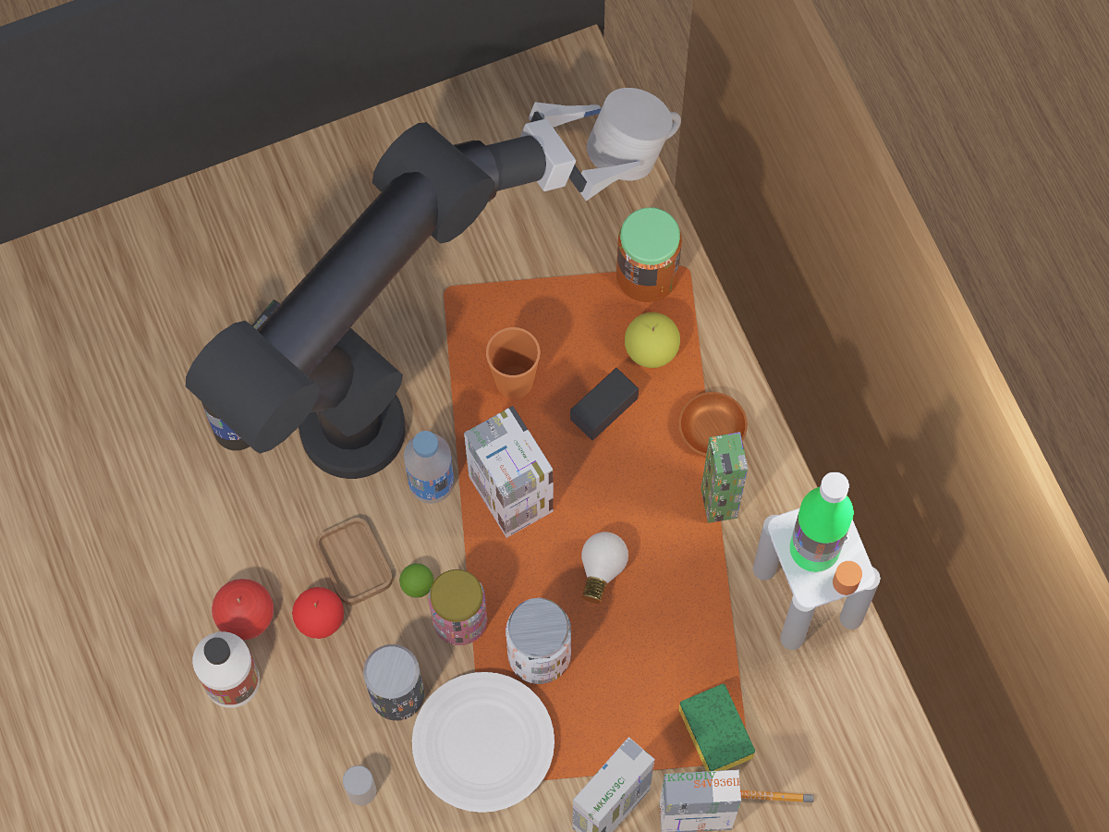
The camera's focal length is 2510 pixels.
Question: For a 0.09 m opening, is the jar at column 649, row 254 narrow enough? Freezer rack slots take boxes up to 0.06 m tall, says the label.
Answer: Yes.

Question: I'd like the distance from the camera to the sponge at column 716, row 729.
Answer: 3.02 m.

